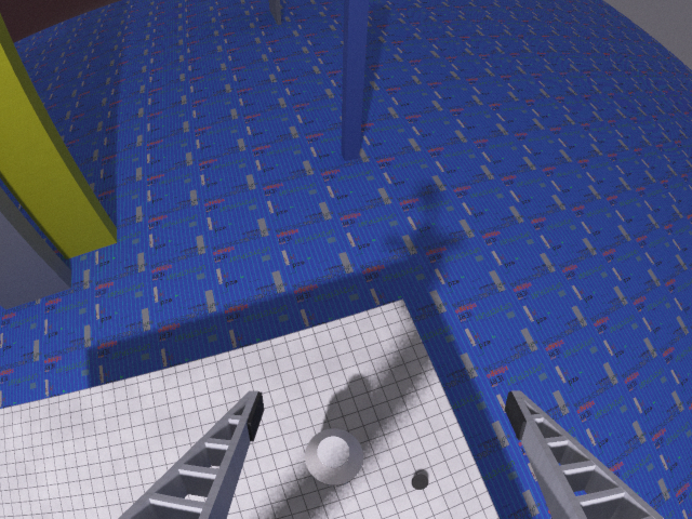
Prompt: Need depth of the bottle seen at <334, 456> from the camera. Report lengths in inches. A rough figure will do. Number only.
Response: 14

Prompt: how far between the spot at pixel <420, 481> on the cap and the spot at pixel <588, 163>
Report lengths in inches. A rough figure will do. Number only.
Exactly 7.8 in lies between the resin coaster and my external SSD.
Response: 85

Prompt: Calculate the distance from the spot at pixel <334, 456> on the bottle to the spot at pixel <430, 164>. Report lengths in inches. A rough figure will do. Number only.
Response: 69

